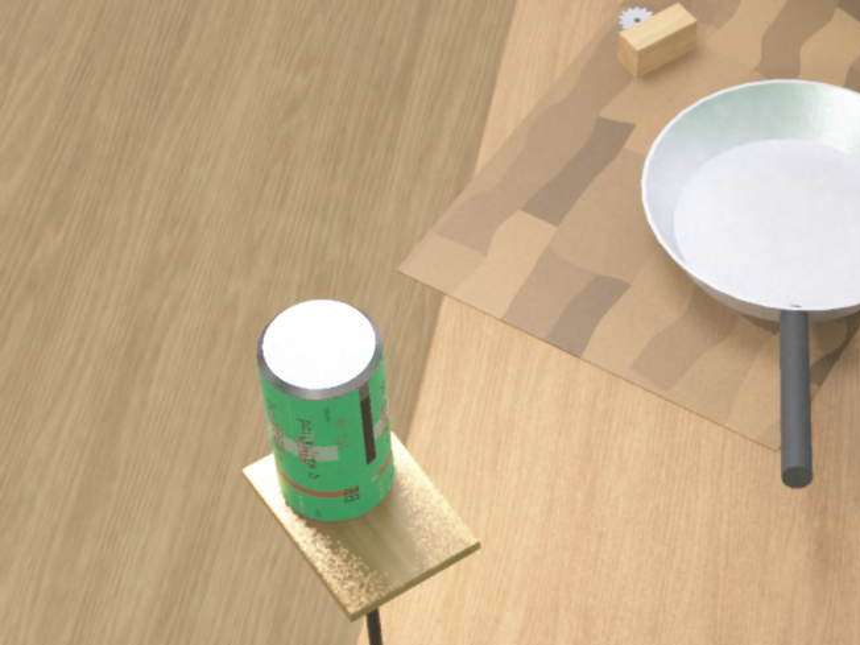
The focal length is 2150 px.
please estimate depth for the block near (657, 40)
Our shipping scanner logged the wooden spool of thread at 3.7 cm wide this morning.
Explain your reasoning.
Real size ≈ 4.0 cm
Opposite edges: (646, 19), (668, 61)
Size in pixels = √((668 - 646)² + (61 - 19)²) = 47 px
Distance = focal length × real size / size in pixels = 2150 × 4.0 / 47 = 183.0 cm
